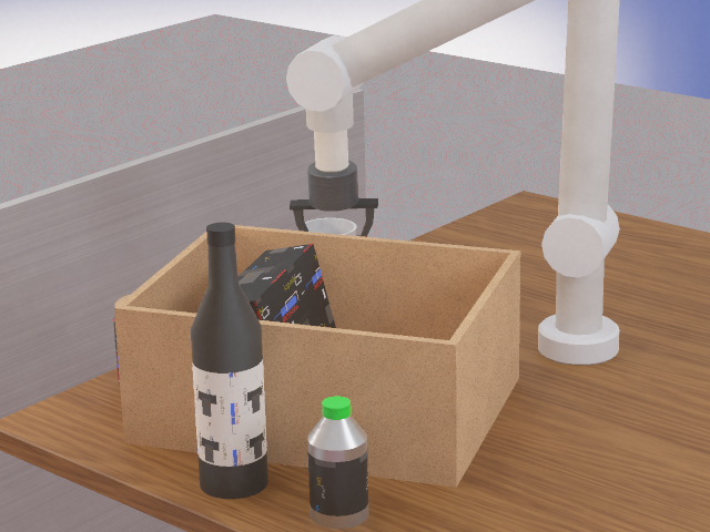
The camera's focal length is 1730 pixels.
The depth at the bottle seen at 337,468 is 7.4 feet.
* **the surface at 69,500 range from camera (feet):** 11.2
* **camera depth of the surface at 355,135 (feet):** 12.6
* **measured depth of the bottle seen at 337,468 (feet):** 7.4
